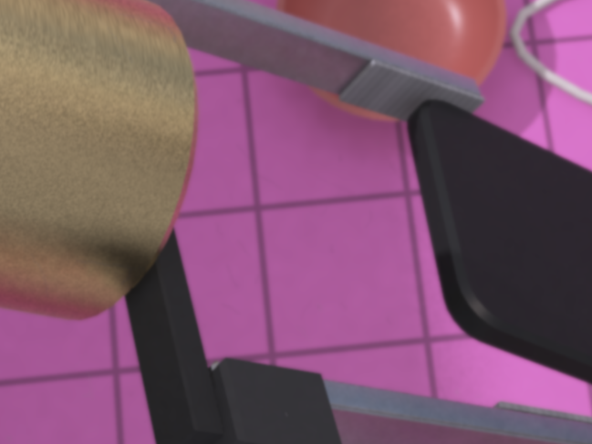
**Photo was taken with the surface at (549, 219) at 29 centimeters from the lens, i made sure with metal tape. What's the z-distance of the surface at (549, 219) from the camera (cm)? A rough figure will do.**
29

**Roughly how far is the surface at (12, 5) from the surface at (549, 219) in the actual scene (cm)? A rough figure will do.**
13

